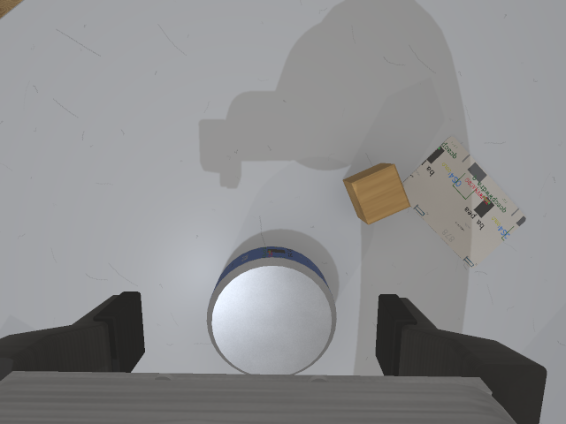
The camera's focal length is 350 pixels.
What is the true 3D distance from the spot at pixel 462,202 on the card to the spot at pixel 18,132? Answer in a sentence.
It comes to 12.2 inches.

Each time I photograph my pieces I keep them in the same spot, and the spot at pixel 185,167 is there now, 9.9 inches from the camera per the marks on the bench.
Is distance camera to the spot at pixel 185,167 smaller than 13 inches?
Yep.

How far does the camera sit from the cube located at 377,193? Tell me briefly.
Depth: 9 inches.

